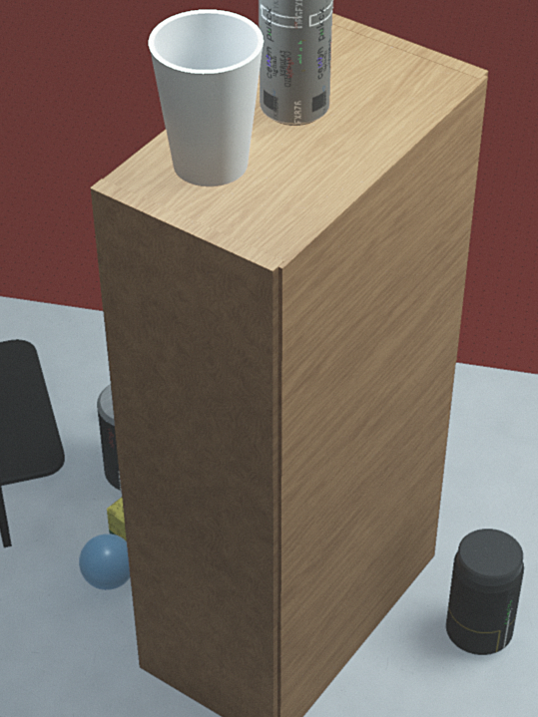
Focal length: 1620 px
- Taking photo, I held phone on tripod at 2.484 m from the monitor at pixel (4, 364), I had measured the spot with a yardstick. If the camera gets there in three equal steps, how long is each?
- 0.828 m.
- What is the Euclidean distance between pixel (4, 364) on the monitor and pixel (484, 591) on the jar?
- 0.872 m.
